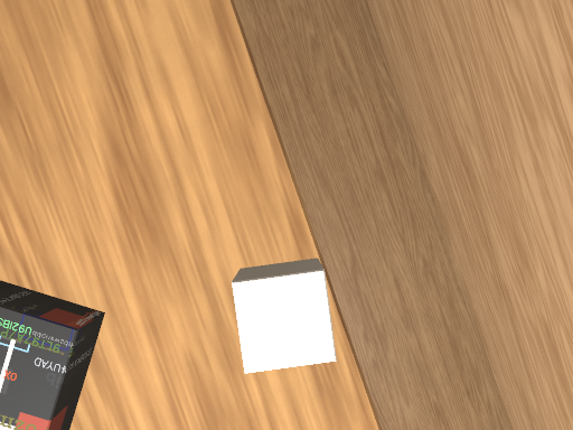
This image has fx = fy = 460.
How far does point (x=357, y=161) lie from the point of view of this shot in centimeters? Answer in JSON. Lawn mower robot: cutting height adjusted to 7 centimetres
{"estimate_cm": 98}
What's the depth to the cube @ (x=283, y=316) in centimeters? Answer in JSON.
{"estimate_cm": 24}
